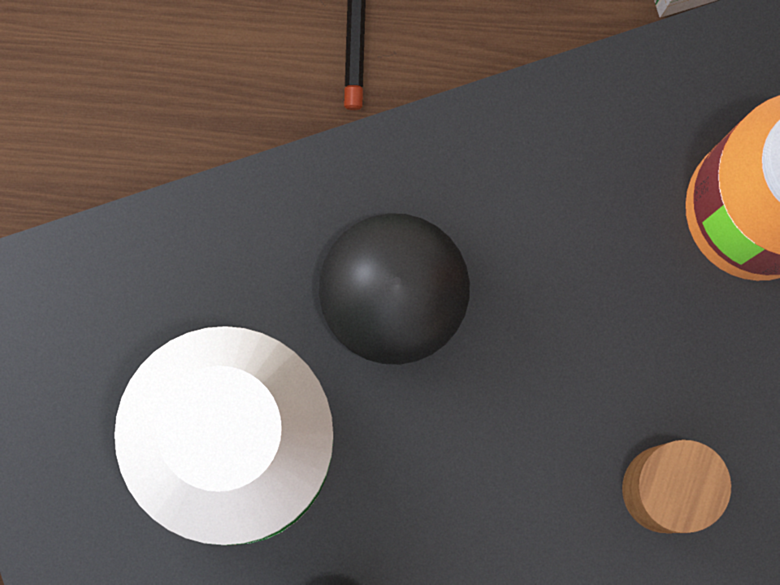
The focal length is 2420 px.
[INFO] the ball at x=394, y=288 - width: 0.042 m
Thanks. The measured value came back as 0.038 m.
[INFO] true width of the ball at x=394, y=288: 0.038 m
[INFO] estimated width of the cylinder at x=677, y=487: 0.023 m
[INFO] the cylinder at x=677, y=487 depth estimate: 0.607 m
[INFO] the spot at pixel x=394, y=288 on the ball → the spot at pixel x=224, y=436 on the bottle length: 0.09 m
